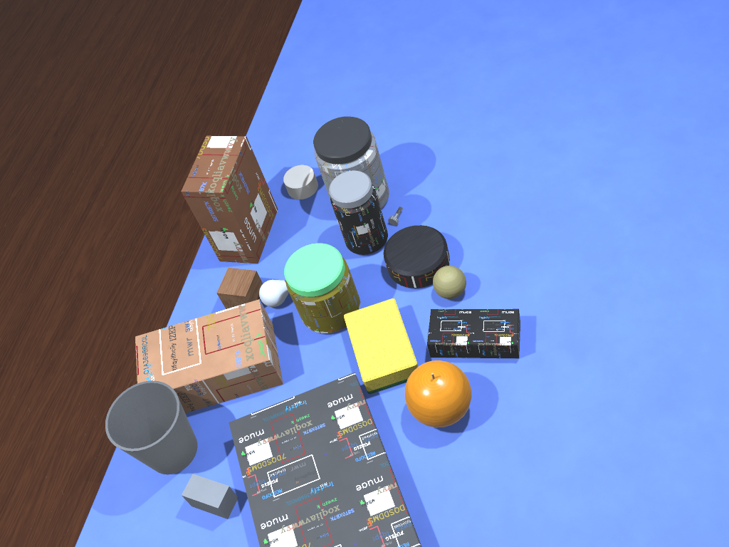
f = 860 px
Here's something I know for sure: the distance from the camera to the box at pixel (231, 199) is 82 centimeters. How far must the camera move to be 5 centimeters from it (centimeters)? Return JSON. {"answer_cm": 77}
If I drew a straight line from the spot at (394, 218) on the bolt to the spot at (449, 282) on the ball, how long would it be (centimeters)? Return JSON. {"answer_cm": 11.7}
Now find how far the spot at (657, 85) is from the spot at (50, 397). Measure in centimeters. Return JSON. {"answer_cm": 114.2}
